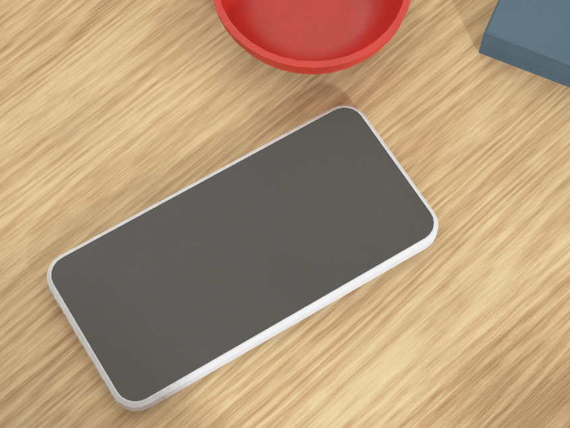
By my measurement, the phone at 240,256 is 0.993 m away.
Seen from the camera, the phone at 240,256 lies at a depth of 0.993 m.
